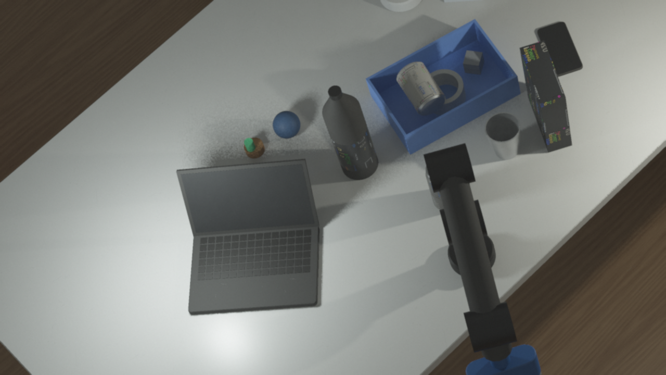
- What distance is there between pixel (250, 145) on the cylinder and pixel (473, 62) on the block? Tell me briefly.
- Looks like 57 centimeters.
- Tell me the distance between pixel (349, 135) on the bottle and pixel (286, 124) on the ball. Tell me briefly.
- About 26 centimeters.
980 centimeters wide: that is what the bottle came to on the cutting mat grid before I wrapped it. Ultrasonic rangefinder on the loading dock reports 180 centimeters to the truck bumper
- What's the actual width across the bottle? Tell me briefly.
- I think there's been a mix-up: it looks like 9 centimeters, not 980 centimeters.
